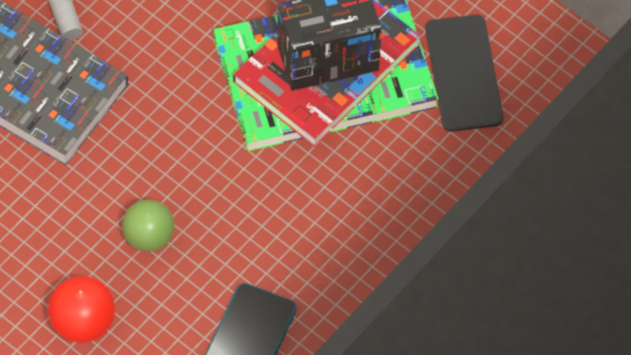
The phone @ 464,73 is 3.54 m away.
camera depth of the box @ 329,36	3.45 m
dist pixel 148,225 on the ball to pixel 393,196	0.21 m
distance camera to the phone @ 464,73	3.54 m
